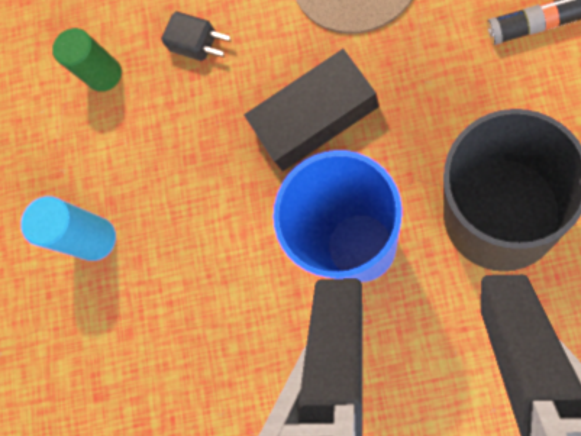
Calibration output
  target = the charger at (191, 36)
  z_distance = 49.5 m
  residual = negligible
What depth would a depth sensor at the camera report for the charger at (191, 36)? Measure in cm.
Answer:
That 49.5 m doesn't fit this picture. I'd estimate 49.5 cm.
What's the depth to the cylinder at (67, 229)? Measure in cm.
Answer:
43.5 cm
